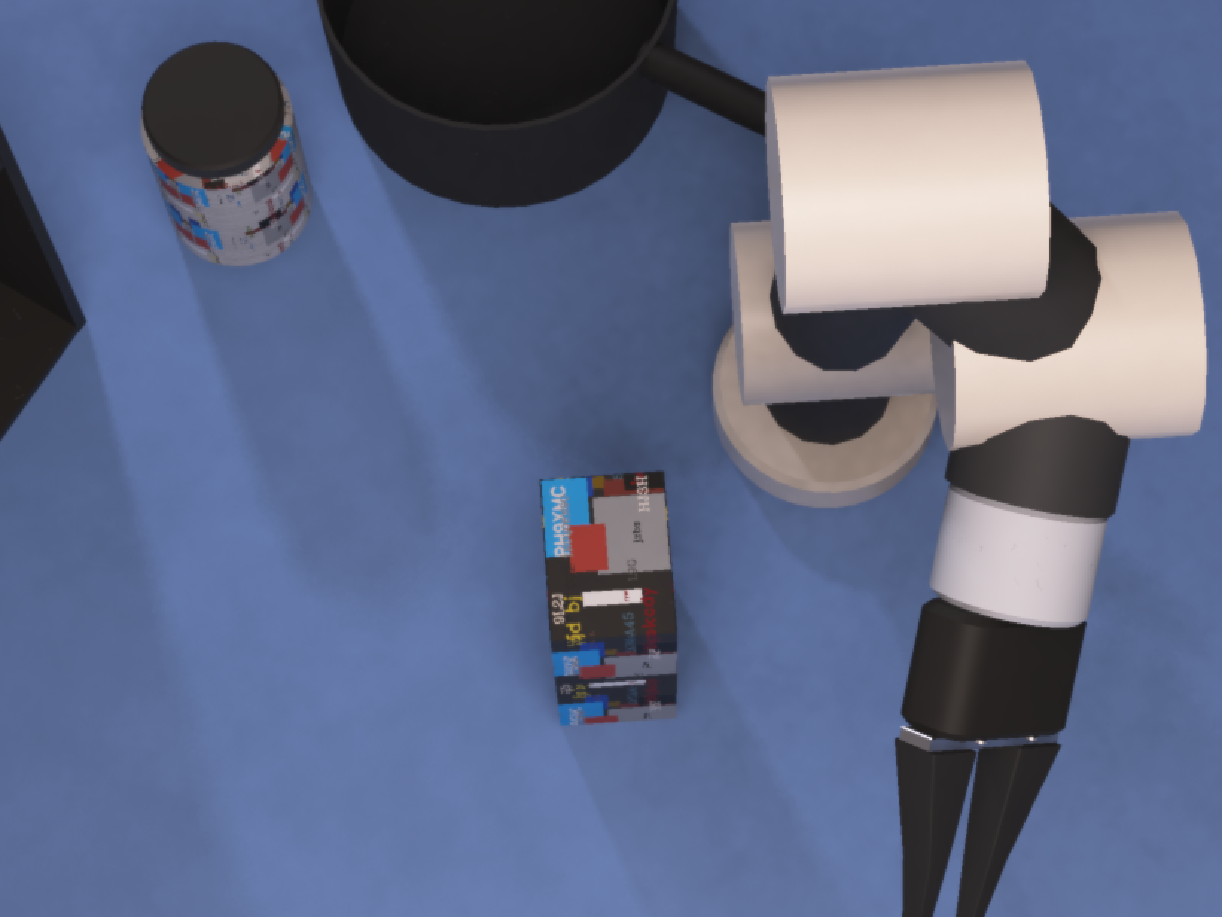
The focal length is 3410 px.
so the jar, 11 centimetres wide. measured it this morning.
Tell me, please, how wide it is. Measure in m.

Edge to edge, the jar spans 0.11 metres.

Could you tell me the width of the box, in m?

For the box, the width is 0.09 metres.

